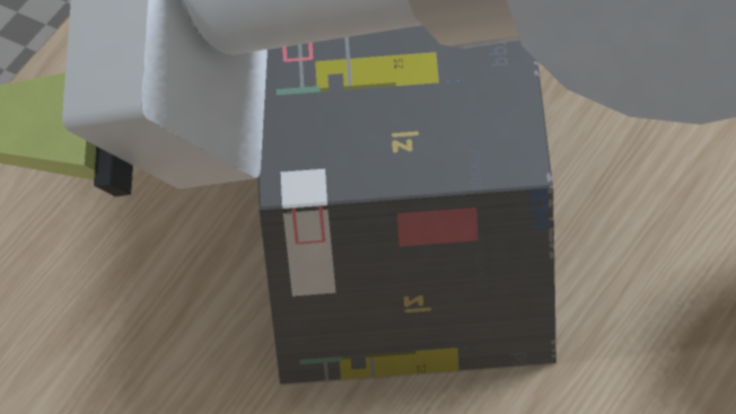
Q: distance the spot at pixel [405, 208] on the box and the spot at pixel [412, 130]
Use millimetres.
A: 32 mm
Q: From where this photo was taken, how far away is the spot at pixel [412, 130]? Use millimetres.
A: 1191 mm
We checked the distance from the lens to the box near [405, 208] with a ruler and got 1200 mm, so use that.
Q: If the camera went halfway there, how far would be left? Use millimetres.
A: 600 mm
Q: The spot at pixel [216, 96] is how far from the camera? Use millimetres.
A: 920 mm
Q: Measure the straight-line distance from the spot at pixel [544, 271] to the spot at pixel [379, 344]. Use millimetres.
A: 71 mm
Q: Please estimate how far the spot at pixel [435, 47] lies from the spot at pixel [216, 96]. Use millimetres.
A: 330 mm
